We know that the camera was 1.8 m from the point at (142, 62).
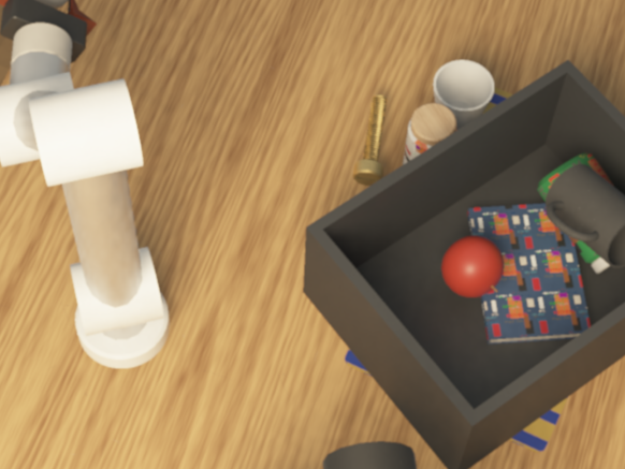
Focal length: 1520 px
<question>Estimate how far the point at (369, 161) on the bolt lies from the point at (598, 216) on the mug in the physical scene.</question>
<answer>0.29 m</answer>
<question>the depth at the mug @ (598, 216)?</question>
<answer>1.54 m</answer>
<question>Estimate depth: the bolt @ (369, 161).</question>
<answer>1.7 m</answer>
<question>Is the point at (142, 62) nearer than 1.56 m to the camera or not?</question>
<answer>no</answer>
